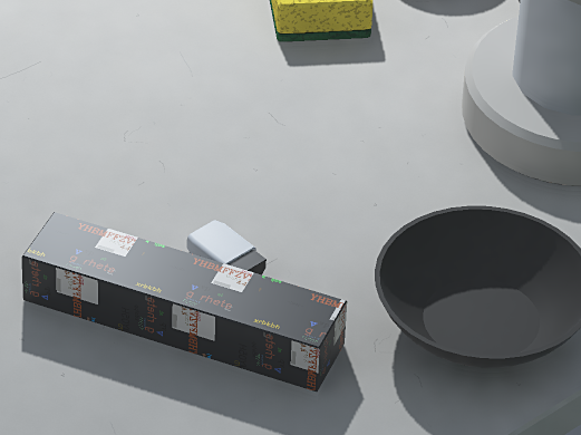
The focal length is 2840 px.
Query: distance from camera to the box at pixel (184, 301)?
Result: 5 ft.
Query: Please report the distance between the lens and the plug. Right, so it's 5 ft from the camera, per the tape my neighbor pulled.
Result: 5 ft.
